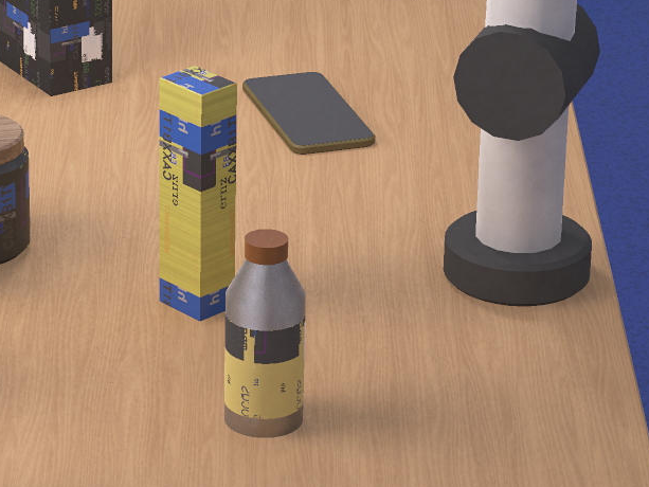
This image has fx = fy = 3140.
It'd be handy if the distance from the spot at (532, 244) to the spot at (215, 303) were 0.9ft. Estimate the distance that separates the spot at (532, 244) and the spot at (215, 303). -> It comes to 0.8ft.
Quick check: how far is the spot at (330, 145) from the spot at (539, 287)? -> My estimate is 1.1ft.
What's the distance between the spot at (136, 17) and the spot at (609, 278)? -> 2.2ft
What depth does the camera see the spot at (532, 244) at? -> The spot at (532, 244) sits about 7.8ft away.
